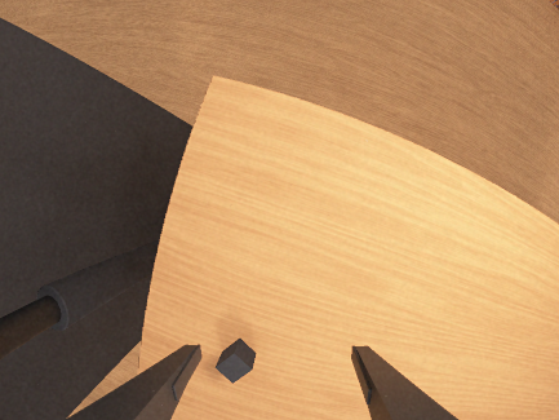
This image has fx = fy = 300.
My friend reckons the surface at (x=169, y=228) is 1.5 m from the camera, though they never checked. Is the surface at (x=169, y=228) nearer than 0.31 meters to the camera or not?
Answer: no
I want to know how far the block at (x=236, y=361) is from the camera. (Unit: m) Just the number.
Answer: 0.367
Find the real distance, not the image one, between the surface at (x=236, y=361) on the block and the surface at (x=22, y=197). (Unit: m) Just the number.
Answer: 0.521
